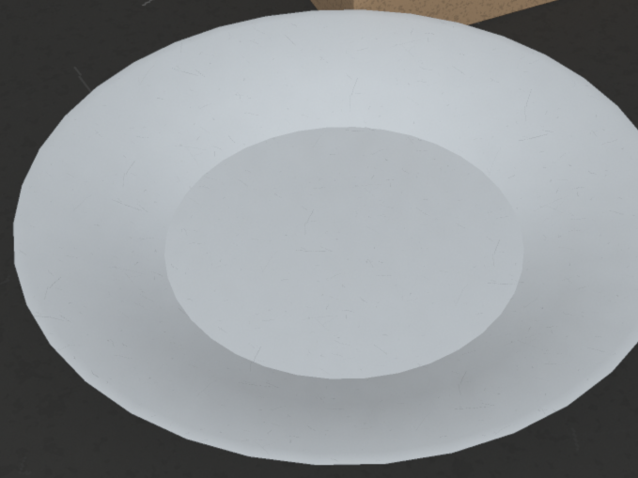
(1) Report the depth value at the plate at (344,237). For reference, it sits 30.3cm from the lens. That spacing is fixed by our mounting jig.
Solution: 30.3cm
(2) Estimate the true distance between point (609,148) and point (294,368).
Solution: Around 9cm
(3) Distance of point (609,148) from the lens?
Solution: Around 30.7cm
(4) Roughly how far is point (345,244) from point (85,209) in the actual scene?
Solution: Around 5.8cm
